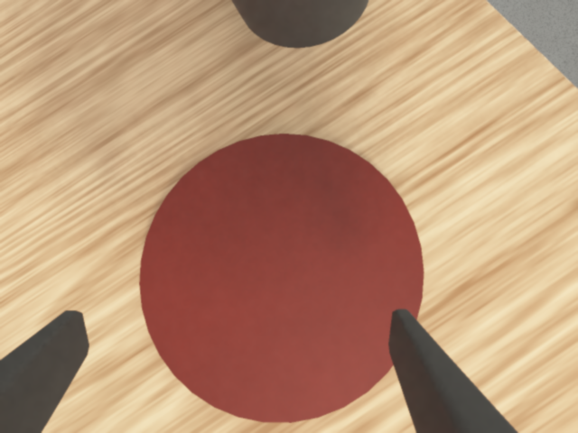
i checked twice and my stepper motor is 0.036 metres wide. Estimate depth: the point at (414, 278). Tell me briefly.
Maybe 0.126 metres.
